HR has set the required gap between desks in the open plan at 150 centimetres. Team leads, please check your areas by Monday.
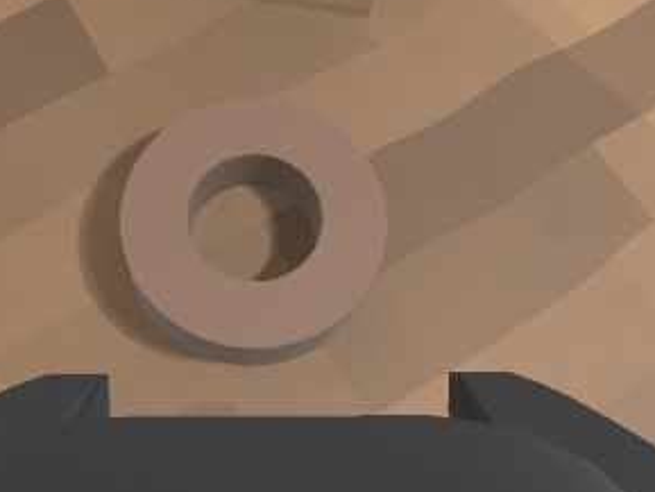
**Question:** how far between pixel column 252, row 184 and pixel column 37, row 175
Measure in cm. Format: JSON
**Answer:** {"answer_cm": 5.5}

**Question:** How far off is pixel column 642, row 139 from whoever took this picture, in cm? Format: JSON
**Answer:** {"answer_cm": 25.3}

